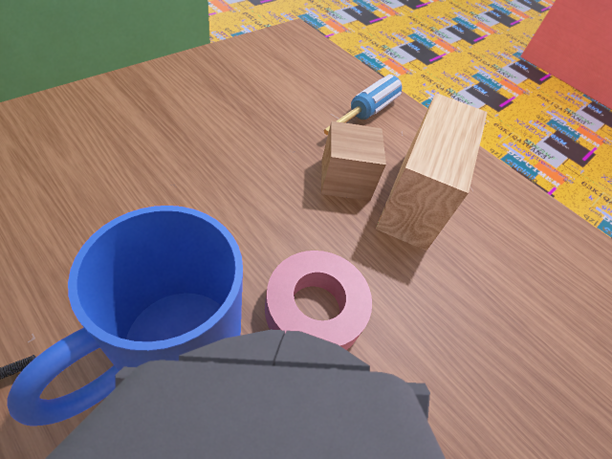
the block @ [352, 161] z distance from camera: 27.7 centimeters.
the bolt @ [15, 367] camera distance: 19.5 centimeters.
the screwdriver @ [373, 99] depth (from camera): 35.5 centimeters.
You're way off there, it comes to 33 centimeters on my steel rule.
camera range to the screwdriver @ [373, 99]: 33 centimeters.
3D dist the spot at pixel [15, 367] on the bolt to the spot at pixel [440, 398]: 21.1 centimeters.
